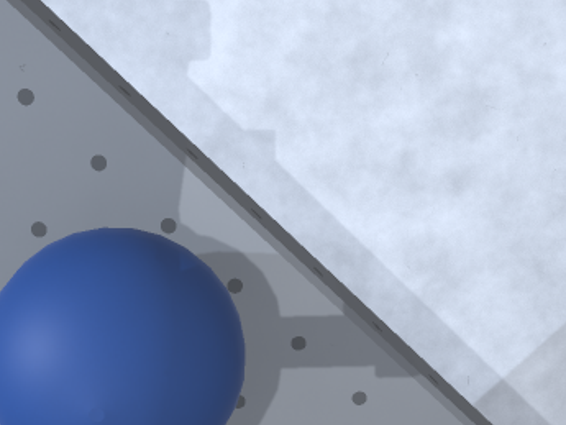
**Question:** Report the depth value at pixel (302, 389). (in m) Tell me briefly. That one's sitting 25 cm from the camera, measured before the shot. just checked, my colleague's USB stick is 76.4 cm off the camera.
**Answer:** 0.25 m.

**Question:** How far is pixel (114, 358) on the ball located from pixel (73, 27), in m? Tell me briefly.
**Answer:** I get 0.827 m.

